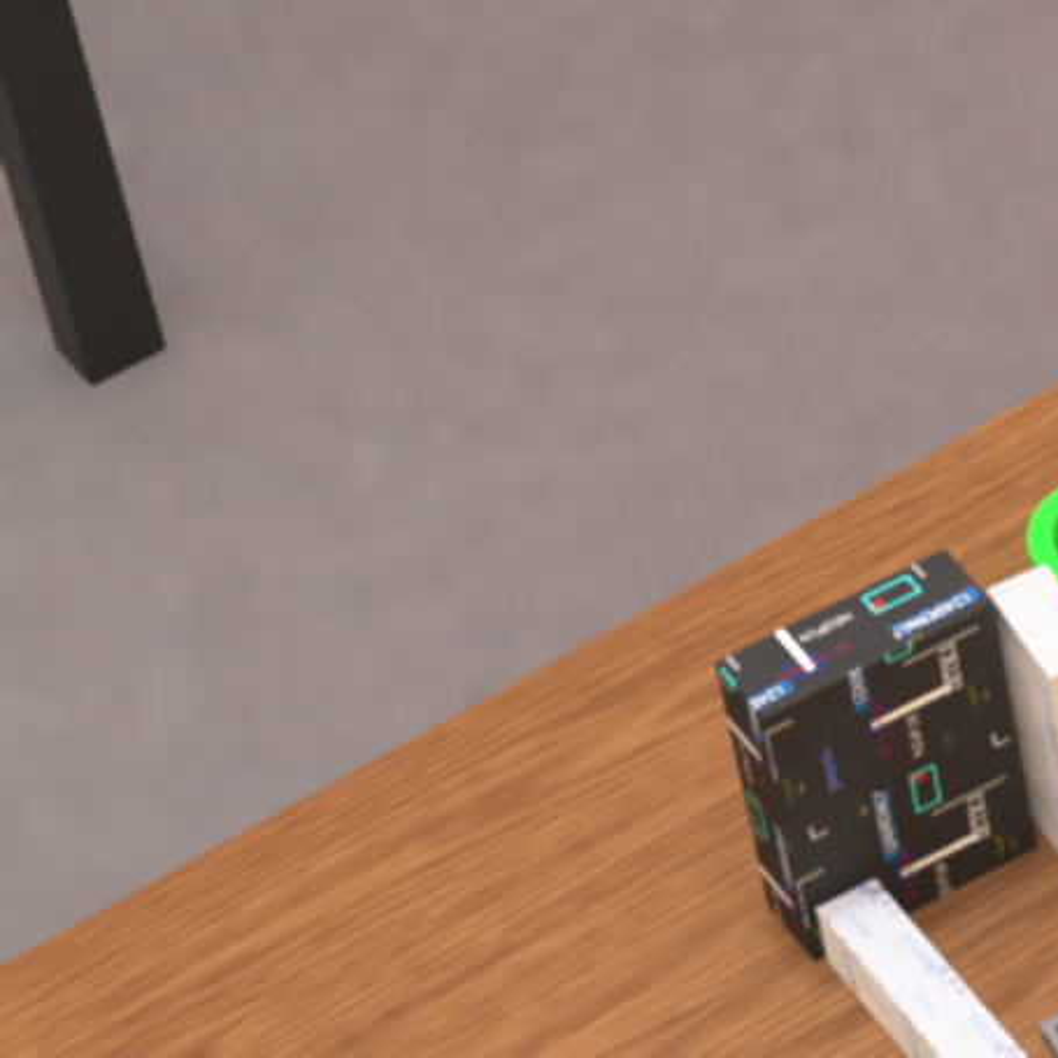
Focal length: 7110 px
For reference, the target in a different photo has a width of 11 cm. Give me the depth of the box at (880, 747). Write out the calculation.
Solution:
Physical size ≈ 16.5 cm
Edges: (749, 819), (1008, 692)
Apparent size = √((1008 - 749)² + (819 - 692)²) = 288 px
Depth = focal length · physical size / apparent size = 7110 · 16.5 / 288 = 407.3 cm
